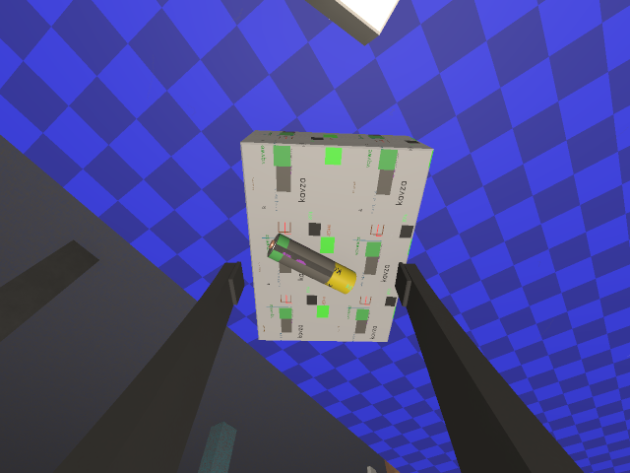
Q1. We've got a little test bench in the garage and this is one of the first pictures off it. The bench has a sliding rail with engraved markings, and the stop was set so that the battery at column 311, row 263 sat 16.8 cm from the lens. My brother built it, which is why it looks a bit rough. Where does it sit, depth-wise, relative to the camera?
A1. 16.8 cm.

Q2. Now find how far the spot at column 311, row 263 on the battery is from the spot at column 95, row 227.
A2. Approximately 170.6 cm.

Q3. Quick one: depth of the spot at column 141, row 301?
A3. Approximately 167.5 cm.

